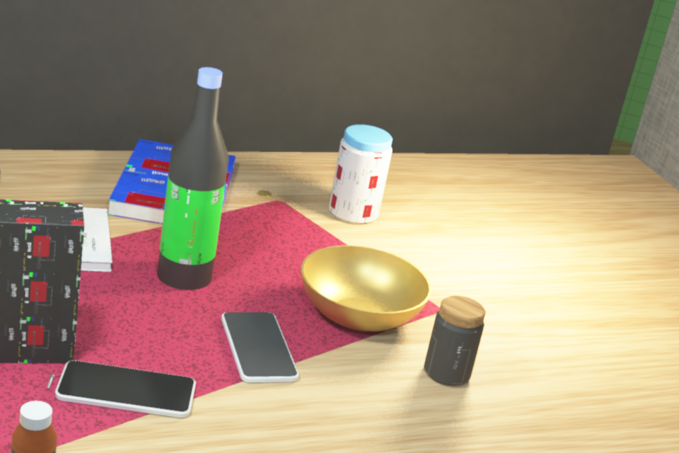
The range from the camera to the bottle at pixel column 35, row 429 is 45.1 inches.
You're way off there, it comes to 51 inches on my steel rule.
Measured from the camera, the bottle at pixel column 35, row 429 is 51 inches away.
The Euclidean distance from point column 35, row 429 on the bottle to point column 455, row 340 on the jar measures 24.3 inches.
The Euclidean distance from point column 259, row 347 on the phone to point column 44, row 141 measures 32.3 inches.
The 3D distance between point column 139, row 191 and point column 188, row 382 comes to 20.8 inches.
